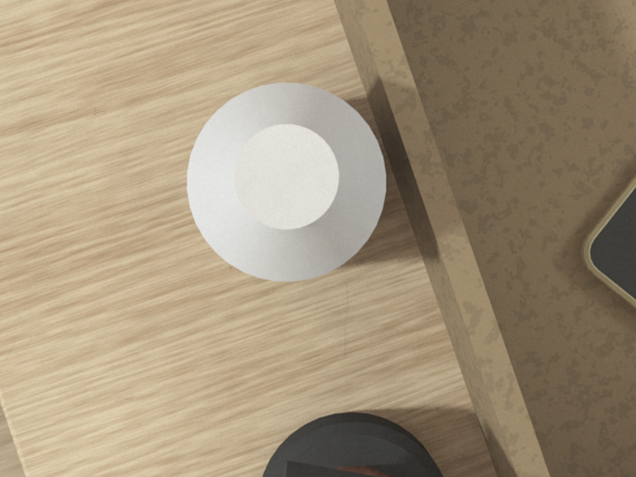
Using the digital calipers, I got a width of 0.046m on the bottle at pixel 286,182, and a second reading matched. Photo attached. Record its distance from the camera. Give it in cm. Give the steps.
Physical size = 4.6 cm (given)
Edge pixels: (187, 182), (385, 182)
Size in the image = 385 - 187 = 198 px
Focal length ≈ 1370 px
Distance from the camera = focal length × physical size / size in the image = 1370 × 4.6 / 198 = 31.8 cm
